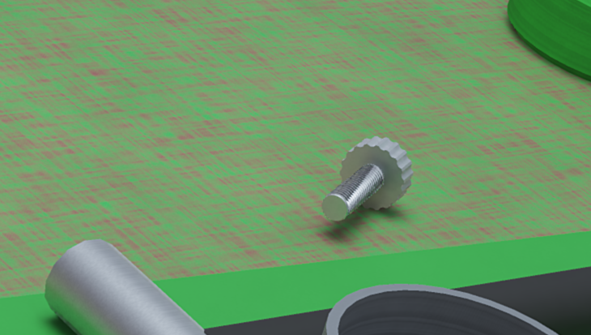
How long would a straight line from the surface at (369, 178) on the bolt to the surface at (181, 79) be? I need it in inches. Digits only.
4
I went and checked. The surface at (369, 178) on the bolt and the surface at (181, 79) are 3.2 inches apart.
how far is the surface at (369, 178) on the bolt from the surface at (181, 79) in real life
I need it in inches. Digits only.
3.2
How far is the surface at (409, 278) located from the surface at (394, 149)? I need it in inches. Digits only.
1.7
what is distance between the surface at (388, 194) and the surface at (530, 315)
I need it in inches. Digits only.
3
